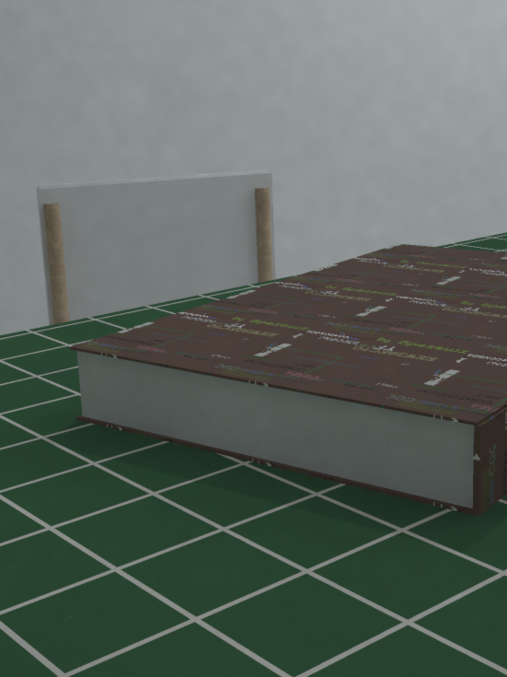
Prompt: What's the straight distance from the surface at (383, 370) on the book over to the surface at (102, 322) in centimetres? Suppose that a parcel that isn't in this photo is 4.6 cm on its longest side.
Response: 24 cm

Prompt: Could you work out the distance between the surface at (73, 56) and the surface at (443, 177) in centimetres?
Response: 99.7 cm

